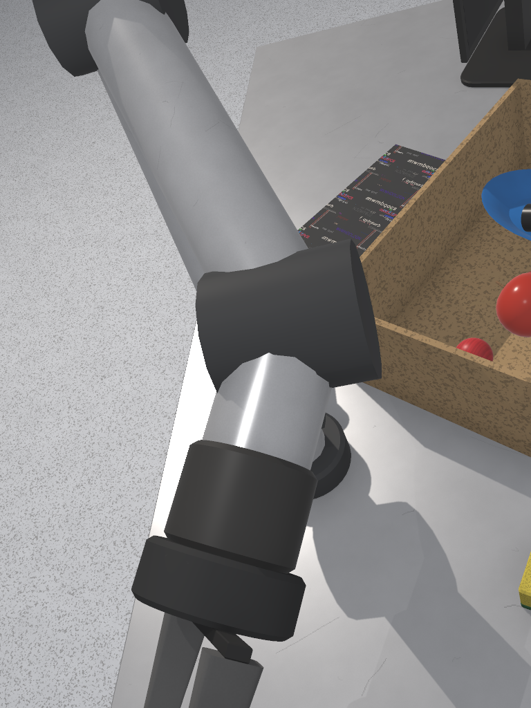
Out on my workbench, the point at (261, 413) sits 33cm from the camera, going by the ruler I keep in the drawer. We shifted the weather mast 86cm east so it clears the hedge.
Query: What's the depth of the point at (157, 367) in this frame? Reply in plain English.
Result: 184.6cm from the camera.
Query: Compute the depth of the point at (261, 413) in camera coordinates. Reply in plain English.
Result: I'll go with the given 33cm.
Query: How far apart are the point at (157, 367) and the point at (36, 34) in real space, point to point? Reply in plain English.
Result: I get 239.7cm.
